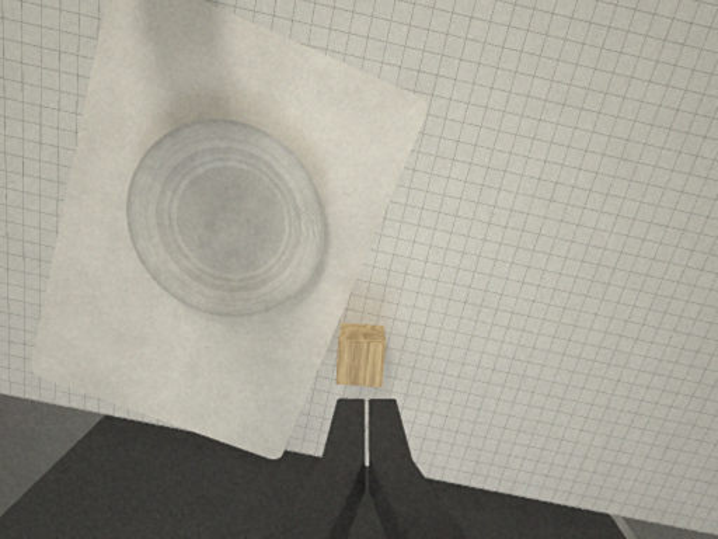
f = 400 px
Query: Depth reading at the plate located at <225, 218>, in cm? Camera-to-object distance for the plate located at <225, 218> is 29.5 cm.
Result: Depth: 29.5 cm.
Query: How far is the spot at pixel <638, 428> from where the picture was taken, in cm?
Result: Depth: 33.7 cm.
